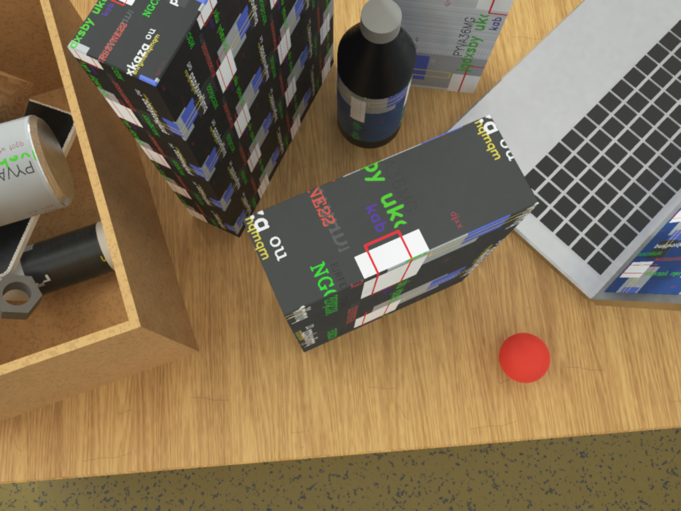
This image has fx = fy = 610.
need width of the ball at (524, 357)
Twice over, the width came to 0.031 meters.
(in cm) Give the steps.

Physical span = 3.1 cm, as given
There's nothing to calculate: the width is 3.1 cm.
